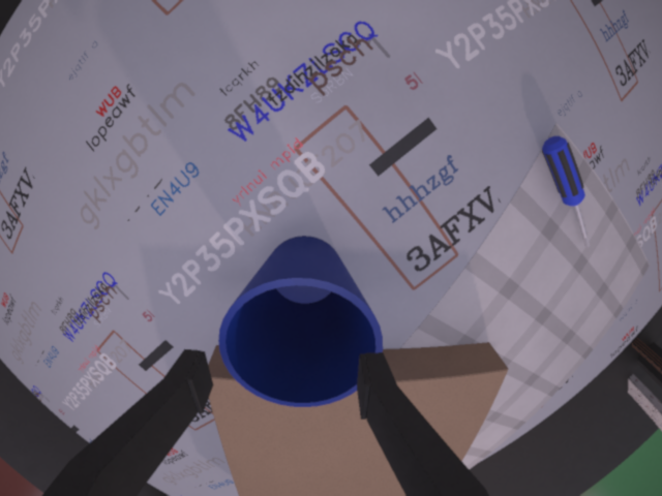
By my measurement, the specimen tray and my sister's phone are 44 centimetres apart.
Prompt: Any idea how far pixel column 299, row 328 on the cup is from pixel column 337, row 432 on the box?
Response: about 9.3 centimetres

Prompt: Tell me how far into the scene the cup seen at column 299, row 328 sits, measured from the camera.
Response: about 18.2 centimetres

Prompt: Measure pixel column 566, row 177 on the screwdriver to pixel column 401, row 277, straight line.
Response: about 13.2 centimetres

